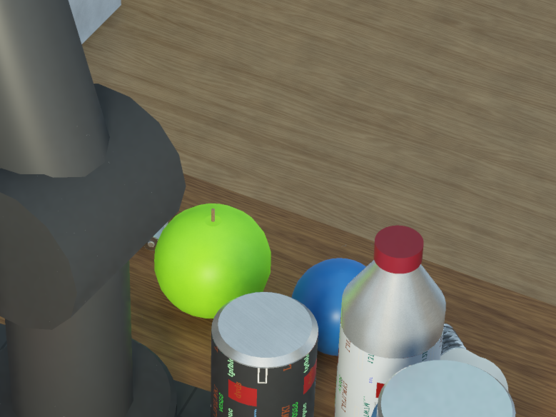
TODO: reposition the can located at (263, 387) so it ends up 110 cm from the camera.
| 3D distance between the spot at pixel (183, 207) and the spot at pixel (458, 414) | 39.3 cm |
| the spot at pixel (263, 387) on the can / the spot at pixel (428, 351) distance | 10.9 cm |
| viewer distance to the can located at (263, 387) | 125.6 cm |
